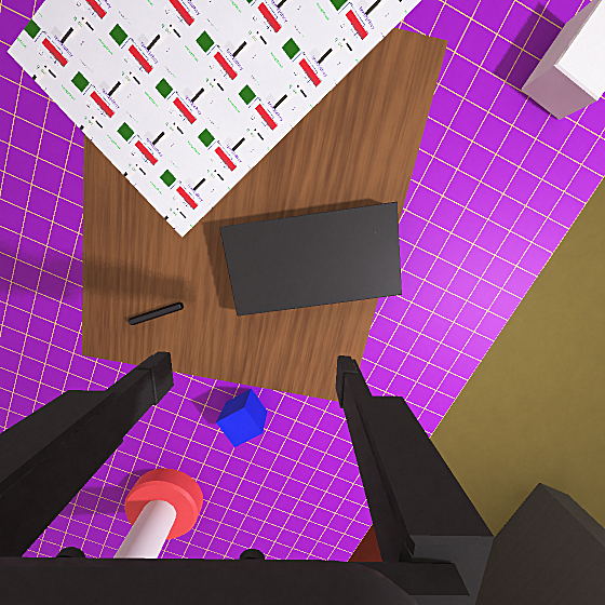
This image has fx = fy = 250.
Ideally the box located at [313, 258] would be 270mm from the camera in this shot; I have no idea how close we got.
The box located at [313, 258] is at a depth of 235mm.
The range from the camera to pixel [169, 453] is 310mm.
